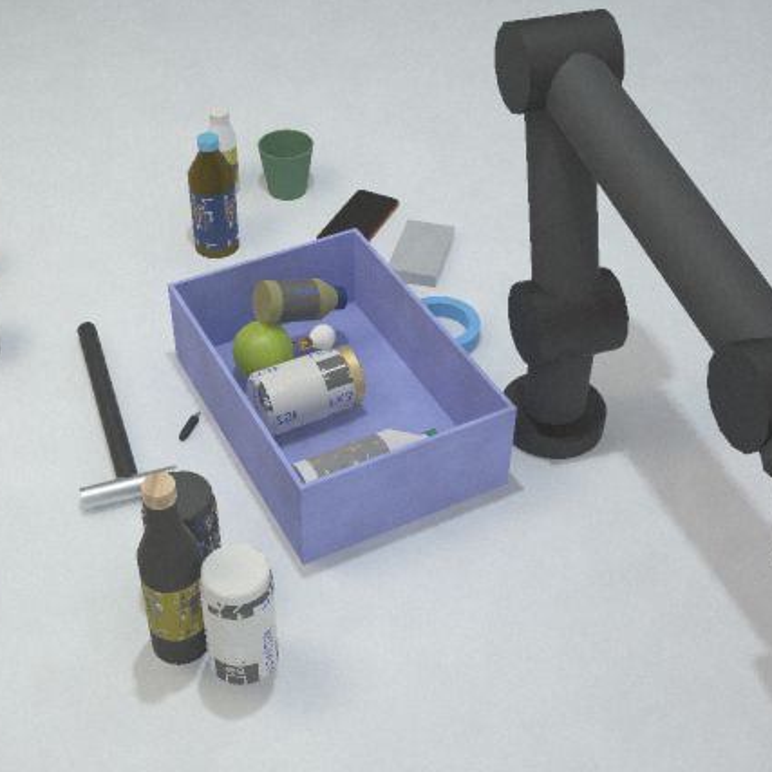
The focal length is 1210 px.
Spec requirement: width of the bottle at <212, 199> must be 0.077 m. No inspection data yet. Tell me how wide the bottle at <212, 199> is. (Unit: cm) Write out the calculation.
Depth ~ 166.7 cm
Opposite edges: (191, 196), (236, 193)
Apparent size = sqrt((236 - 191)**2 + (196 - 193)**2) = 45 px
Real size = depth * apparent size / focal length = 166.7 * 45 / 1210 = 6.2 cm
